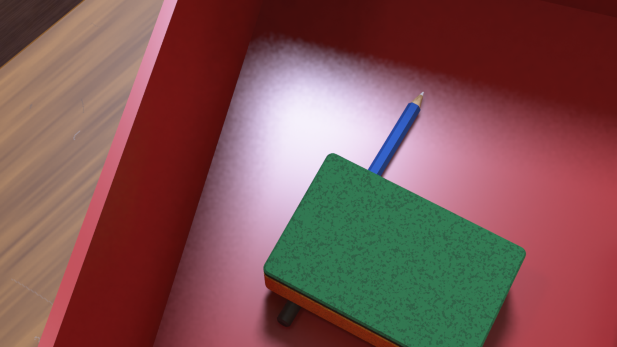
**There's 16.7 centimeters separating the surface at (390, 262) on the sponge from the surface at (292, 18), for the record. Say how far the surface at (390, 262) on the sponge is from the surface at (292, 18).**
16.7 centimeters.

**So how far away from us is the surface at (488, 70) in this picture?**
~55 centimeters.

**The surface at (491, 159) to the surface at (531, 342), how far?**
~9.9 centimeters.

